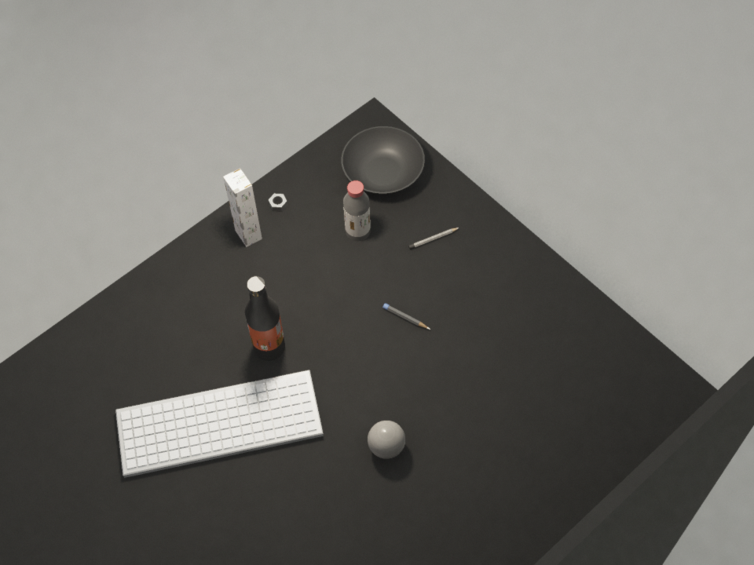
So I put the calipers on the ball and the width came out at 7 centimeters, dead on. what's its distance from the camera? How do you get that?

Real size = 7.0 cm, as given
Edges: (367, 439), (404, 439)
Size in the image = 404 − 367 = 37 px
Focal length ≈ 1150 px
Depth = focal length × real size ÷ size in the image = 1150 × 7.0 ÷ 37 = 217.6 cm
